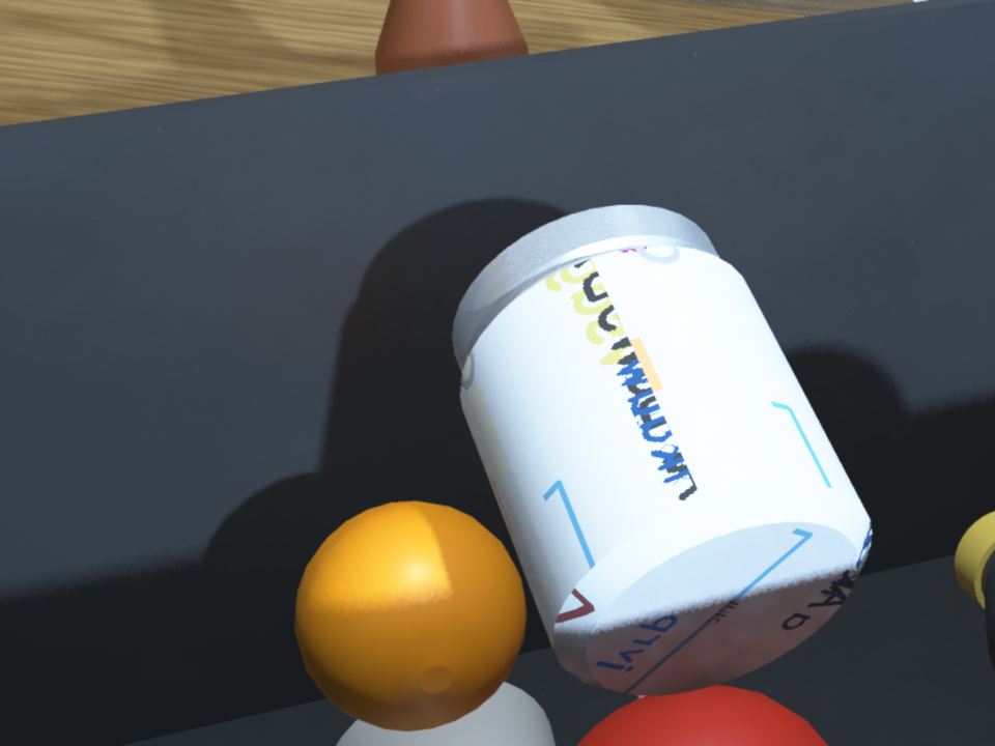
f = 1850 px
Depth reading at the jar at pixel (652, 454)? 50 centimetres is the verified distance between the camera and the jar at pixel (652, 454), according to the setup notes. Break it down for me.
Distance ≈ 50.0 cm (given)
So the depth is 50.0 cm.
